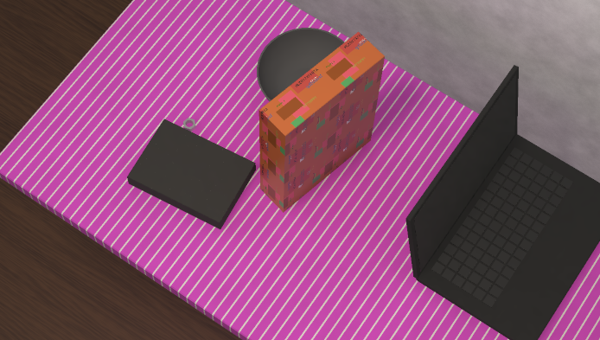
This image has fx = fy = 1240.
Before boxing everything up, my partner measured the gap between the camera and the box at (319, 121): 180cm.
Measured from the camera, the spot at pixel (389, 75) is 210cm away.
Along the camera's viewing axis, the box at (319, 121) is 180cm out.
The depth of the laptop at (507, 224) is 198cm.
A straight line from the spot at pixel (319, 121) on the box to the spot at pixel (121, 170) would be 39cm long.
